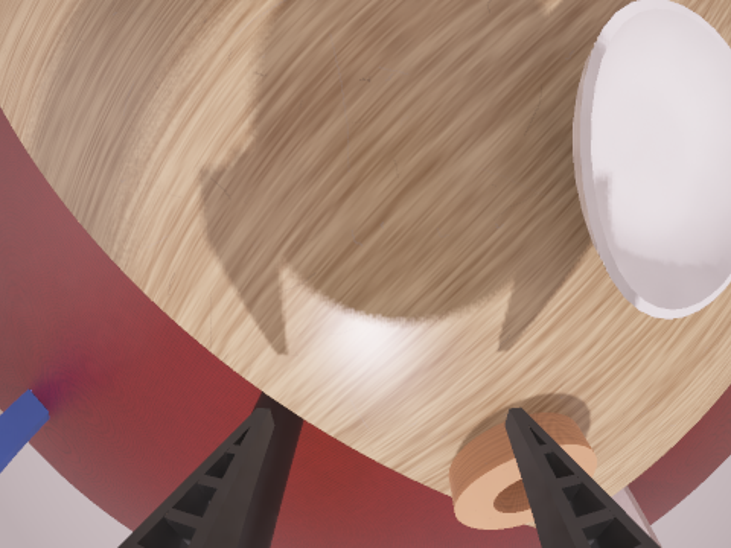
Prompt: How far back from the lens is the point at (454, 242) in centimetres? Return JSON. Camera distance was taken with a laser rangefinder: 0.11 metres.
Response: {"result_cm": 11}

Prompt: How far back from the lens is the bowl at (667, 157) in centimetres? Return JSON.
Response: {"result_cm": 8.6}

